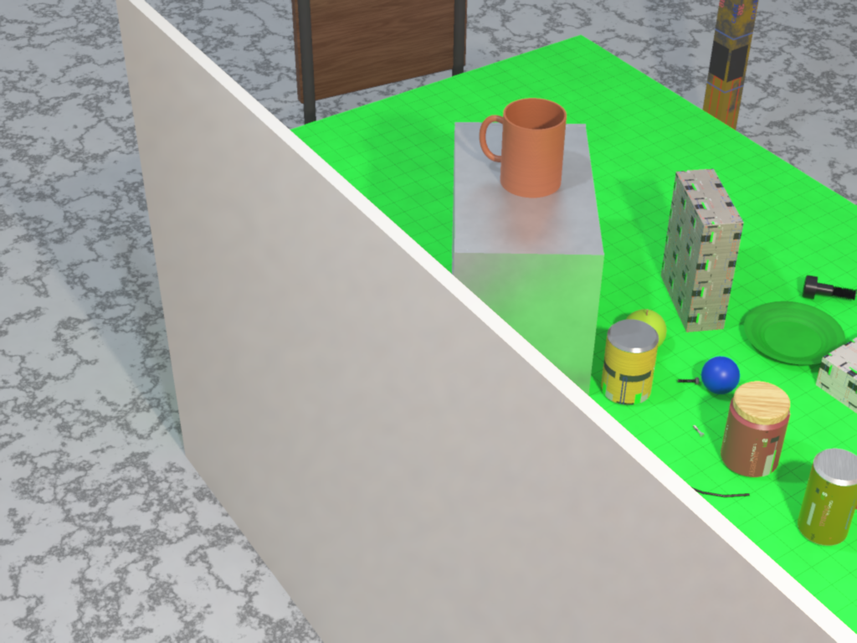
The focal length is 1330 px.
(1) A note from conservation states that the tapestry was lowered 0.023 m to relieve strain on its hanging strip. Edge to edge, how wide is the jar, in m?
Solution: Maybe 0.08 m.
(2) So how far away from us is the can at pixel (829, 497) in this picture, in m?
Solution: 1.7 m, roughly.
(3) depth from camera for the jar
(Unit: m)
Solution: Approximately 1.79 m.
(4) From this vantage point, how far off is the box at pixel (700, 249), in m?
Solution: 2 m, roughly.
